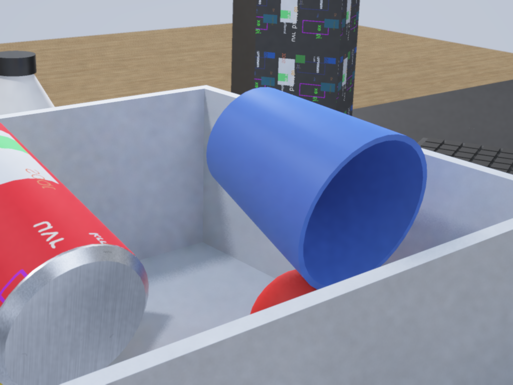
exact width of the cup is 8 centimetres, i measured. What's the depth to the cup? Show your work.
Real span: about 8.0 cm (as stated)
Opposite edges: (258, 227), (372, 124)
Apparent span = sqrt((372 - 258)^2 + (227 - 124)^2) = 154 px
Focal length: about 870 px
Depth = focal length * real span / apparent span = 870 * 8.0 / 154 = 45.2 cm
